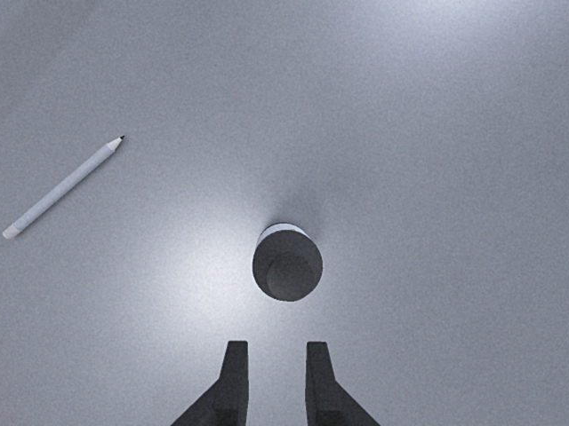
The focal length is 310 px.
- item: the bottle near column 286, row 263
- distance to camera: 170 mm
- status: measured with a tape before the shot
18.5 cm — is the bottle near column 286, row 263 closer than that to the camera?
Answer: yes
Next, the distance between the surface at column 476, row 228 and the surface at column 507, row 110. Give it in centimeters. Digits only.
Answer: 10.3
